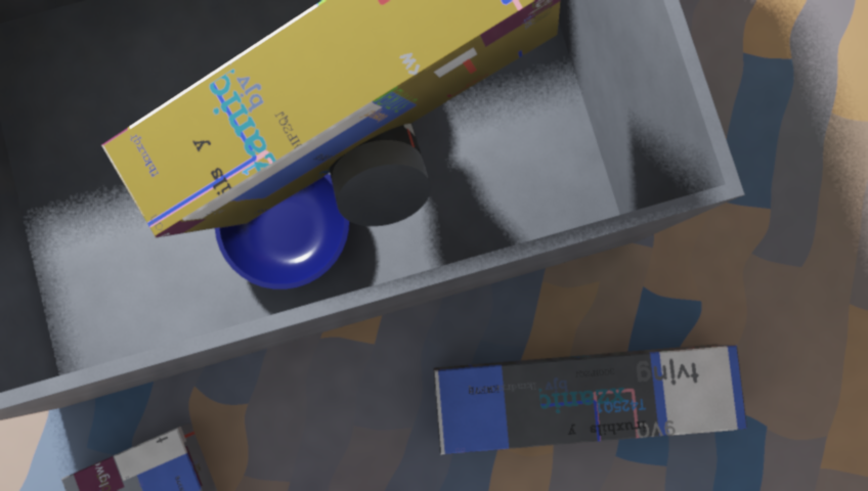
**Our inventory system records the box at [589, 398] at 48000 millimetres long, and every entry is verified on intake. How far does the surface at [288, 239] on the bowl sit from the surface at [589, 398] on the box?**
About 208 millimetres

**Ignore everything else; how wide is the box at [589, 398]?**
About 49 millimetres

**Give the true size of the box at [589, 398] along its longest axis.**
48000 millimetres can't be right. It looks like about 177 millimetres.

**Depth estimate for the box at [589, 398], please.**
About 442 millimetres

